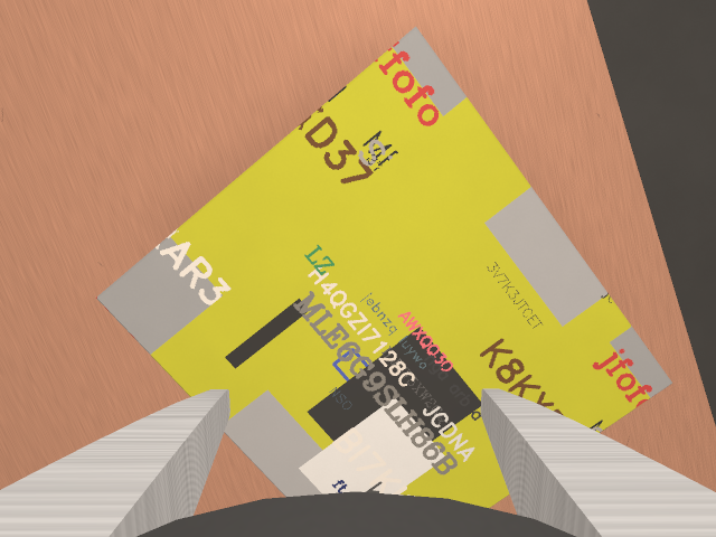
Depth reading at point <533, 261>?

~20.9 cm.

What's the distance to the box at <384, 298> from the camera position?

~21.2 cm.

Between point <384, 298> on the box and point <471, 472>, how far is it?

~9.1 cm.

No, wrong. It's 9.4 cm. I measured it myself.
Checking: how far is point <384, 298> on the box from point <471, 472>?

9.4 cm.

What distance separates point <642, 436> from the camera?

~33.4 cm.

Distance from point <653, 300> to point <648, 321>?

~1.4 cm.

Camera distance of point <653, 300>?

~31.4 cm.

